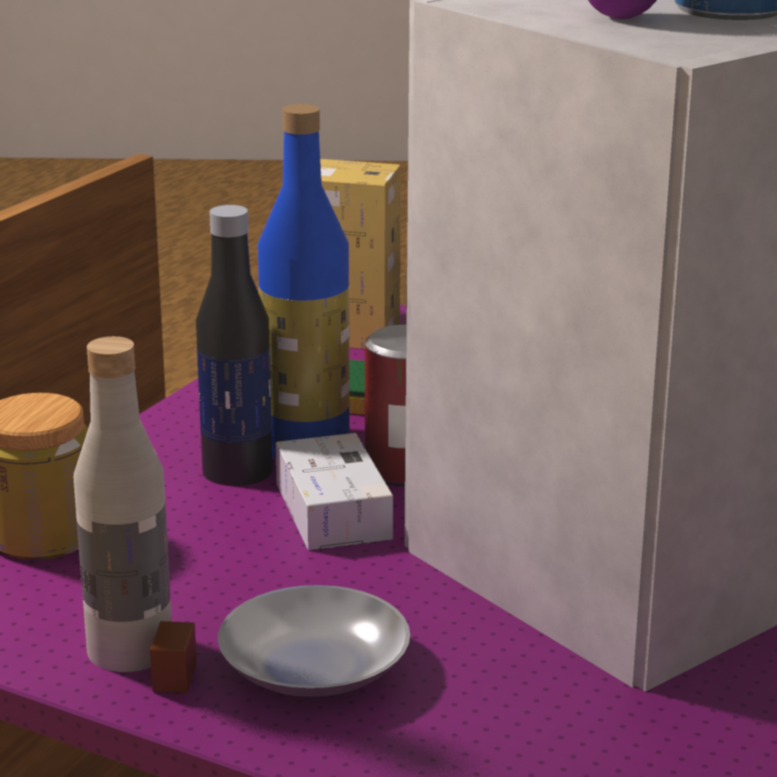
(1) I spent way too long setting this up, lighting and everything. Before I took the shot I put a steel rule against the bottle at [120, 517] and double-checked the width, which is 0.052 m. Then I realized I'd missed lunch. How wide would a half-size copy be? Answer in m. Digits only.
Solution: 0.026
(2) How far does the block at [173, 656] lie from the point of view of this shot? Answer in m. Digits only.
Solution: 1.027
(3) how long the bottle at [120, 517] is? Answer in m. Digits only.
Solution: 0.207
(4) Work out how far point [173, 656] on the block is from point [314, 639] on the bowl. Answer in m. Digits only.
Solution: 0.1
